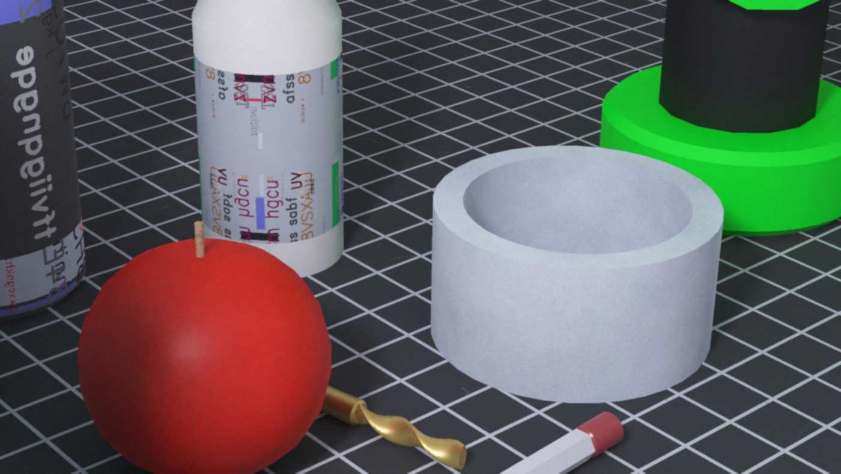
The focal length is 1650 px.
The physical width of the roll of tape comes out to 3.6 inches.
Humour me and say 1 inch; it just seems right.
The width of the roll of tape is 3.6 inches.
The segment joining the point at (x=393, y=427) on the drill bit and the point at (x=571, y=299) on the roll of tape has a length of 2.7 inches.
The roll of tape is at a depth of 20 inches.
